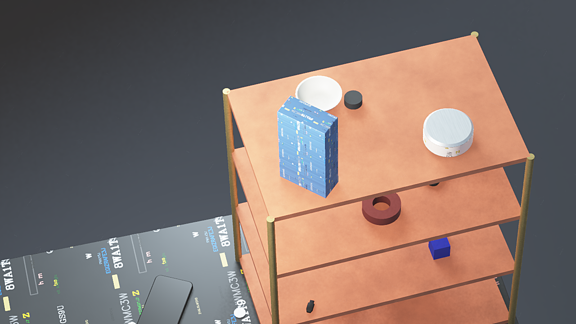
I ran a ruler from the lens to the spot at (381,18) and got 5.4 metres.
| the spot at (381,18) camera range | 5.4 metres |
